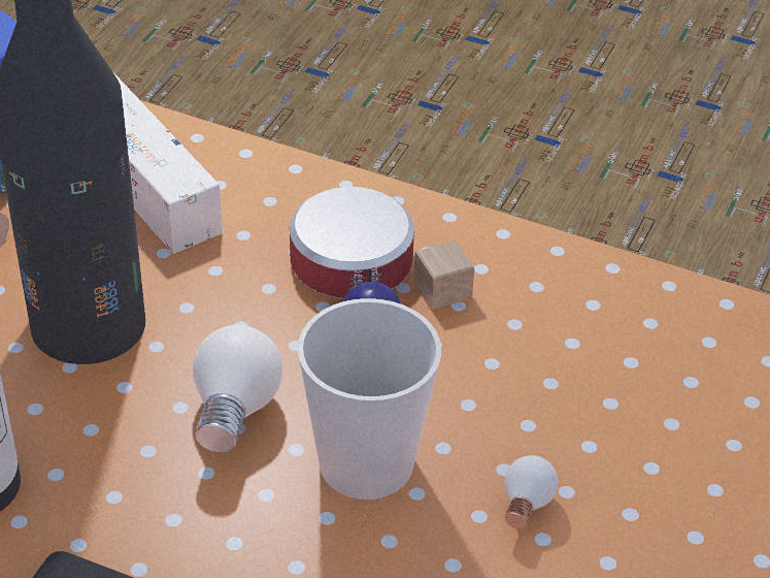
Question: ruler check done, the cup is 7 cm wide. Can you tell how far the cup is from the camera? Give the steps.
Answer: Physical size ≈ 7.0 cm (your figure)
Endpoints: (309, 409), (433, 386)
Size in pixels = √((433 - 309)² + (409 - 386)²) = 126 px
Focal length ≈ 1680 px
Depth = focal length × physical size / size in pixels = 1680 × 7.0 / 126 = 93.3 cm
